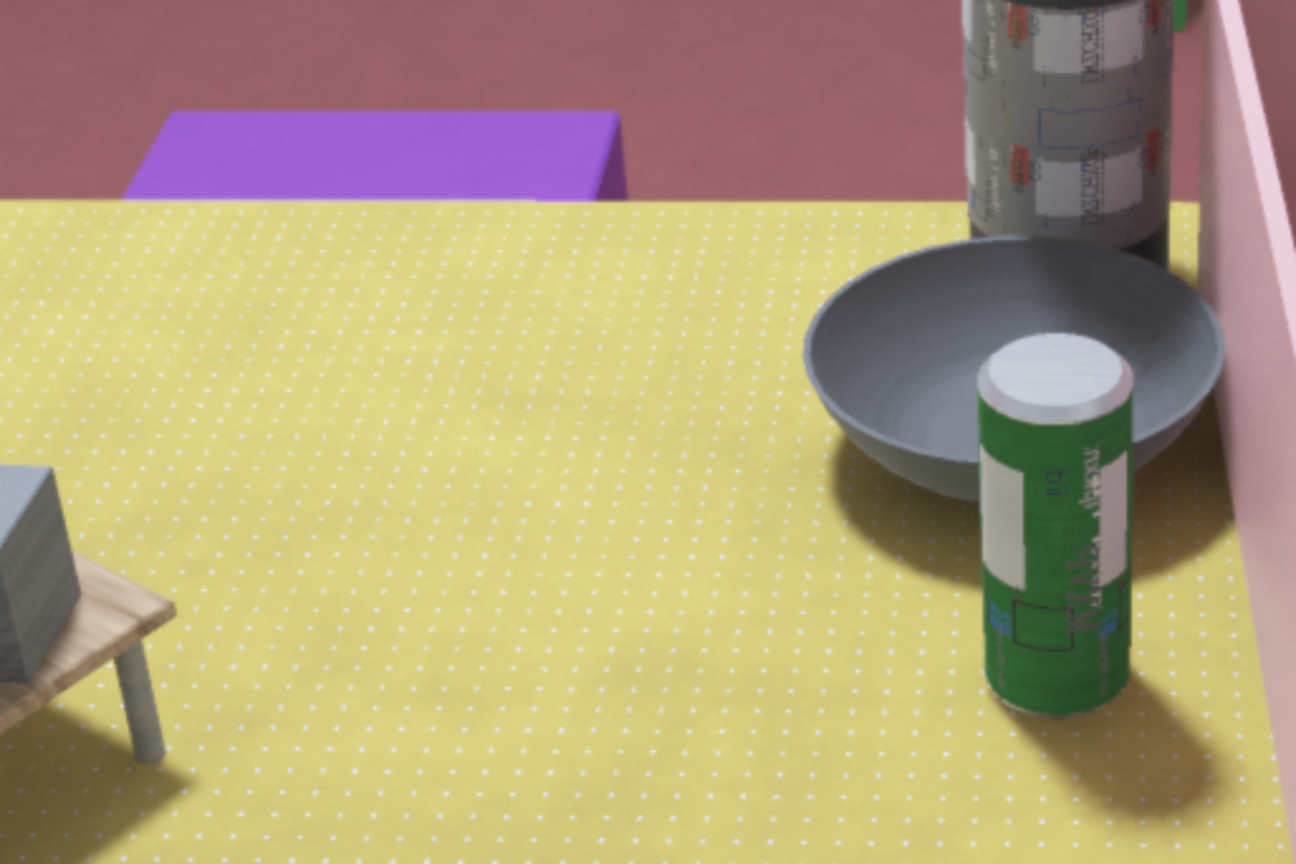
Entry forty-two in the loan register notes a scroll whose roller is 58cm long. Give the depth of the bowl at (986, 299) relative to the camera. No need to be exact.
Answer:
About 125cm.
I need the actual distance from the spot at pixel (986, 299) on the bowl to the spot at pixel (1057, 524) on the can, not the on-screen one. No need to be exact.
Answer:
roughly 25cm
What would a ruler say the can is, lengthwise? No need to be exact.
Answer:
Roughly 14cm.
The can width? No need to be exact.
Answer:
Somewhere near 5cm.
